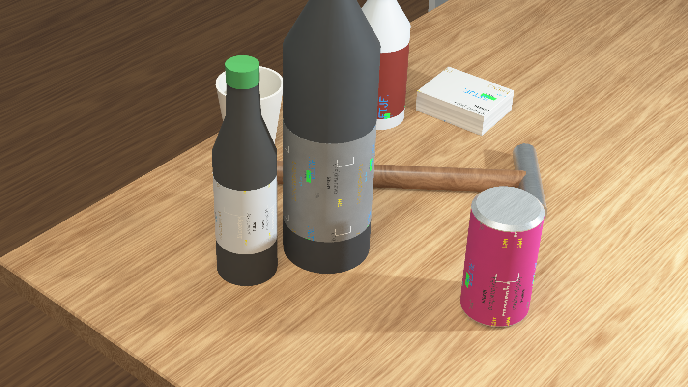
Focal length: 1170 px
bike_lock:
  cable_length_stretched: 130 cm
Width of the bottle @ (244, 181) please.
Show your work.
Distance from the camera ≈ 107.4 cm
Edges: (213, 170), (277, 170)
Size in pixels = 277 - 213 = 64 px
Actual size = distance from the camera · size in pixels / focal length = 107.4 · 64 / 1170 = 5.9 cm
